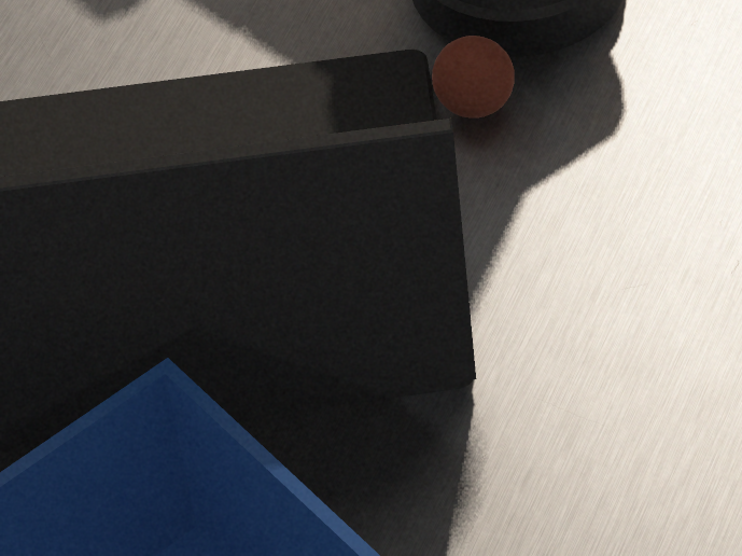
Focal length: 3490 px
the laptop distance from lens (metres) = 1.58
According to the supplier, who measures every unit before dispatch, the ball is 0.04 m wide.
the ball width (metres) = 0.04
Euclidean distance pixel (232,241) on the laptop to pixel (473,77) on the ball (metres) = 0.23
